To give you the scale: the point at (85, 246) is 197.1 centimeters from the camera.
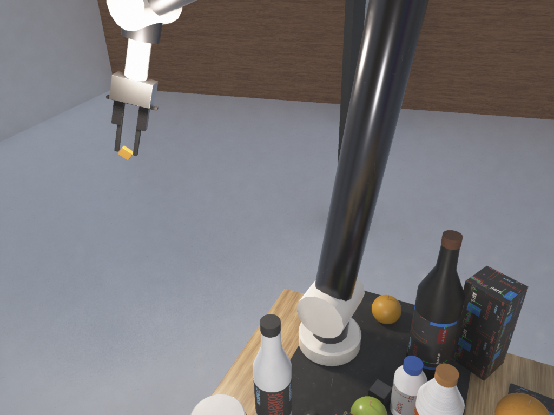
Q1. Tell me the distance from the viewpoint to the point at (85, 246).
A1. That's 197.1 centimeters.

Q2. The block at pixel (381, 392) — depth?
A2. Depth: 67.6 centimeters.

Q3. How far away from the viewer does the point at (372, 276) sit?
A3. That's 175.3 centimeters.

